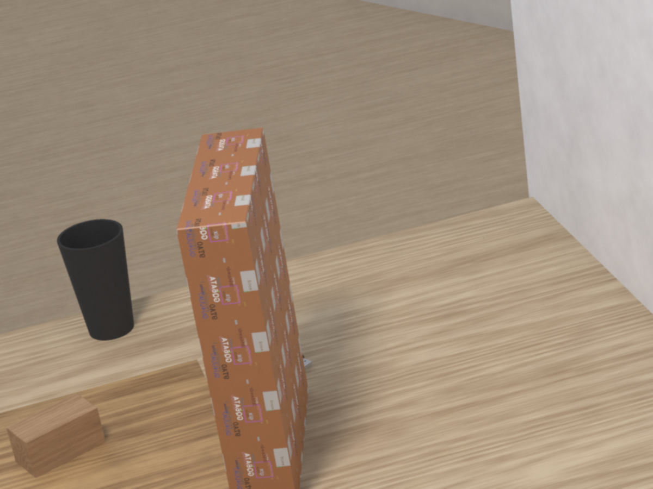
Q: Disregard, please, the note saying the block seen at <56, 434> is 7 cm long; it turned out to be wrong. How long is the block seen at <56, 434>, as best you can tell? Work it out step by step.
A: Depth ≈ 147.9 cm
Edges: (14, 456), (98, 413)
Apparent span = √((98 - 14)² + (456 - 413)²) = 94 px
Focal length ≈ 1630 px
Actual span = depth · apparent span / focal length = 147.9 · 94 / 1630 = 8.5 cm
